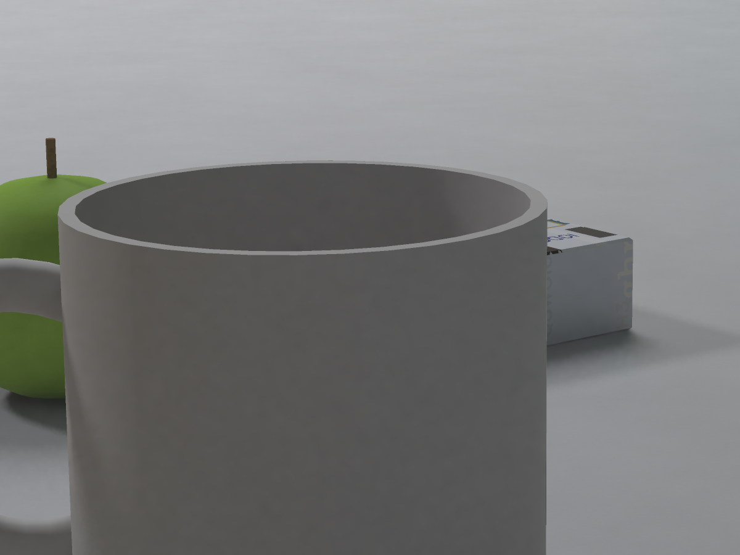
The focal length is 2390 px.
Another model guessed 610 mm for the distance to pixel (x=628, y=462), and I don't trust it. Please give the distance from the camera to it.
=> 561 mm
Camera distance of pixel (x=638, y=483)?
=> 545 mm
